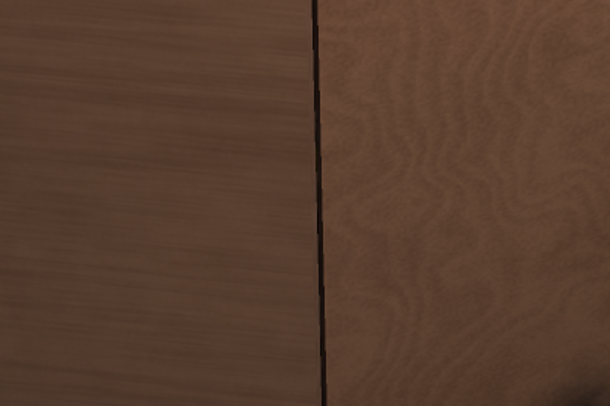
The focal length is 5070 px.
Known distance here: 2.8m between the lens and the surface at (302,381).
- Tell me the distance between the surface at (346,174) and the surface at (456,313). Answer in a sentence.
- It comes to 0.16m.
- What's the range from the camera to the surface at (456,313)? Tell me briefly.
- 2.82m from the camera.
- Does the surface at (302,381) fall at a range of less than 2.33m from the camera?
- no
